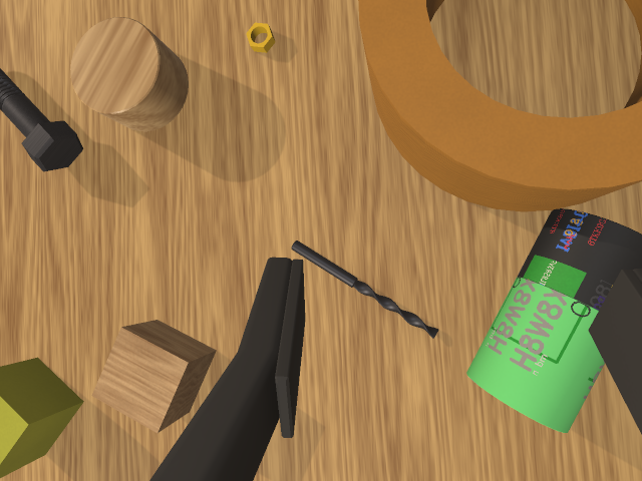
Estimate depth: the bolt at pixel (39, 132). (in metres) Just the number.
0.183
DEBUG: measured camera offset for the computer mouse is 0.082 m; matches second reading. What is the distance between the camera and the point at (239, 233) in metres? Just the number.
0.185
